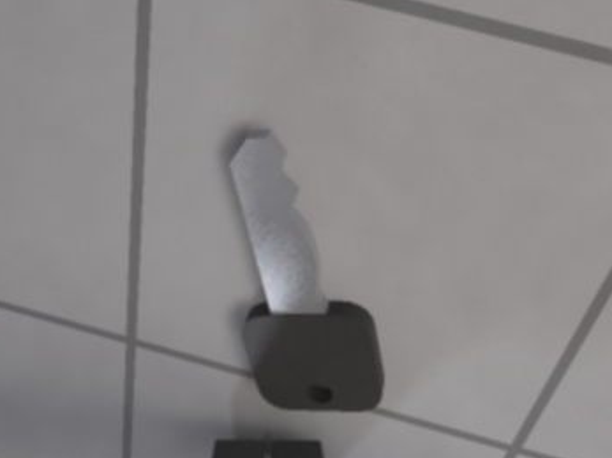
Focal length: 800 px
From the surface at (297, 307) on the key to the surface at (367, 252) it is 1.2 cm.
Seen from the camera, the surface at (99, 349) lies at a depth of 12.2 cm.
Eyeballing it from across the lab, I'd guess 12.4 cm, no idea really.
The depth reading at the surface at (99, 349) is 12.2 cm.
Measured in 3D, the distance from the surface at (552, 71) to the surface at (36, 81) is 5.9 cm.
